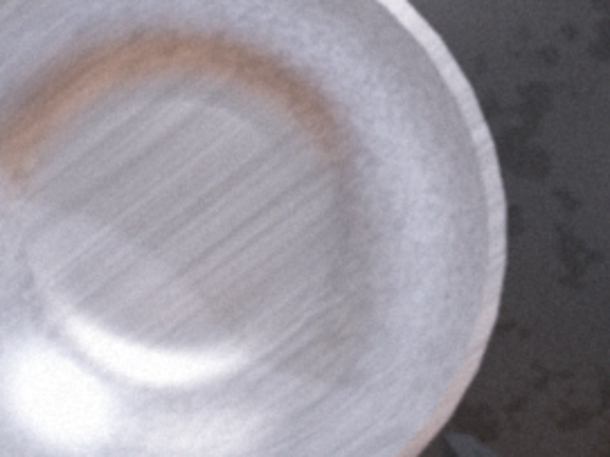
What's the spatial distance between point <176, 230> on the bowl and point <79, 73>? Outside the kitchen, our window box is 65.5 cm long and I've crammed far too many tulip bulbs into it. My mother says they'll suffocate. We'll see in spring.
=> 3.9 cm
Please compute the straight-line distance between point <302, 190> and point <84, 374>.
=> 6 cm
